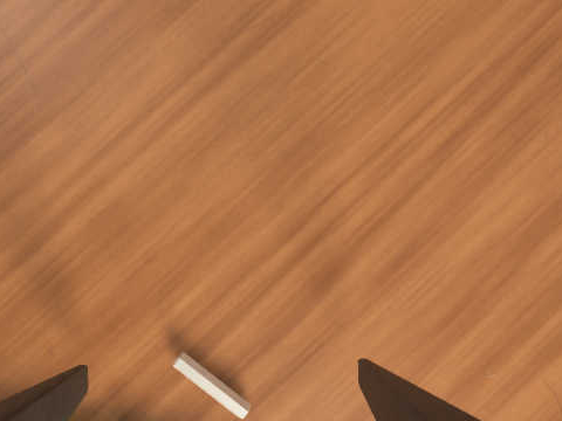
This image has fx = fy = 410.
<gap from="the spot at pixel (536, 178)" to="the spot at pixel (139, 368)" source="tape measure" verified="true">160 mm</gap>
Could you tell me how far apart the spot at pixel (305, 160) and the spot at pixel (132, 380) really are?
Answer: Straight line: 100 mm.
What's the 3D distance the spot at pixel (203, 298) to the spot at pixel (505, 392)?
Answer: I get 115 mm.
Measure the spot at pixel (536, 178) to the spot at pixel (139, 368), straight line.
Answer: It comes to 160 mm.
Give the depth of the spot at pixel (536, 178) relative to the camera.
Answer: That's 157 mm.
